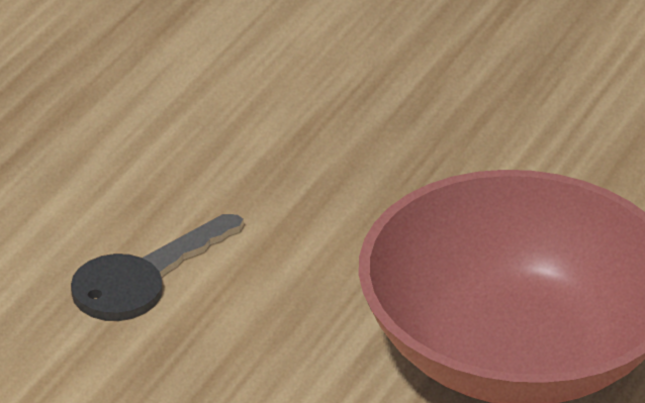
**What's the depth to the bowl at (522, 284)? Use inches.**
25.5 inches

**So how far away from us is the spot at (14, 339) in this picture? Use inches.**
24.9 inches

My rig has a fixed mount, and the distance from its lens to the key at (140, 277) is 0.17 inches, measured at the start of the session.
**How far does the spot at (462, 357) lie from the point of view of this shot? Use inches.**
24.5 inches

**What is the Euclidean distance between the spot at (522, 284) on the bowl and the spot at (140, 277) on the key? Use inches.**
4.2 inches

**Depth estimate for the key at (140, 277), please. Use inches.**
Roughly 25.5 inches. The 0.17 inches figure must have the wrong number or unit.

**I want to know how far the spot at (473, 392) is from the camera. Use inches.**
23.4 inches

